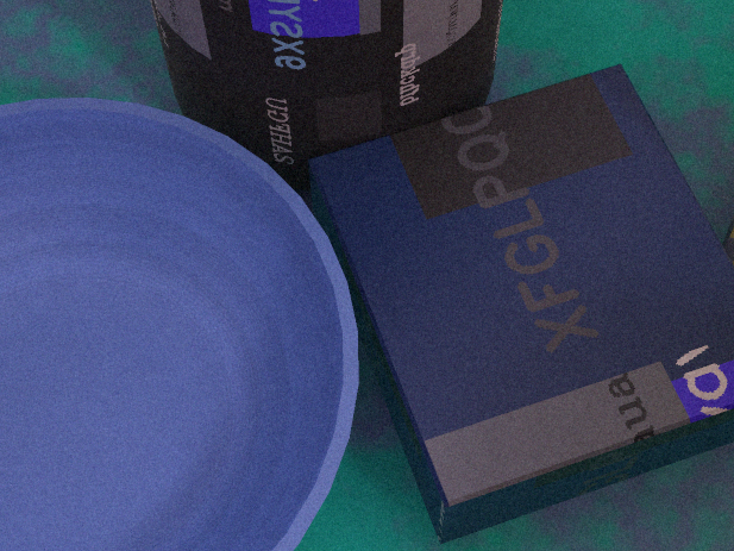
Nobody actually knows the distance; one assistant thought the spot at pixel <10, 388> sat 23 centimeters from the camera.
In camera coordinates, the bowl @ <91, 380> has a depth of 27 centimeters.
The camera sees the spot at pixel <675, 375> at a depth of 25 centimeters.
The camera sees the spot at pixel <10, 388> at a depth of 27 centimeters.
